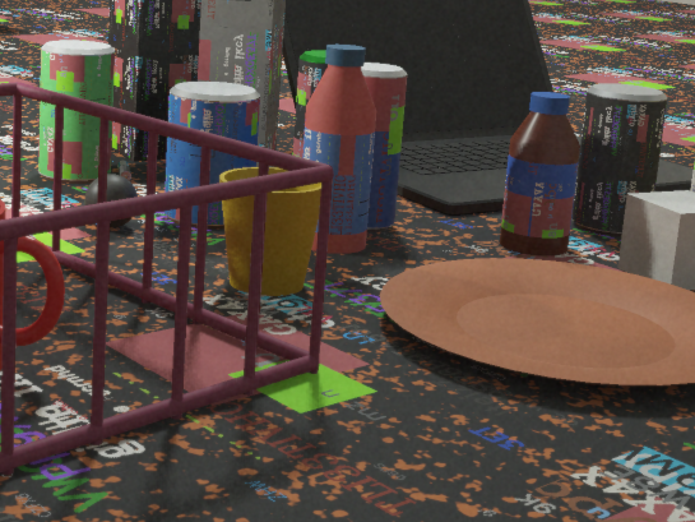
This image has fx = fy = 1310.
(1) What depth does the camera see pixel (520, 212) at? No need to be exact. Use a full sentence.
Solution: The range from the camera to pixel (520, 212) is 1.05 m.
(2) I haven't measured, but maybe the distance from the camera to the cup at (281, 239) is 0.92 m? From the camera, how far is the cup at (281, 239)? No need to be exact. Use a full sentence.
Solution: Seen from the camera, the cup at (281, 239) lies at a depth of 0.89 m.
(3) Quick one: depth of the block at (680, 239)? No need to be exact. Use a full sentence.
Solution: The scene depth at the block at (680, 239) is 0.98 m.
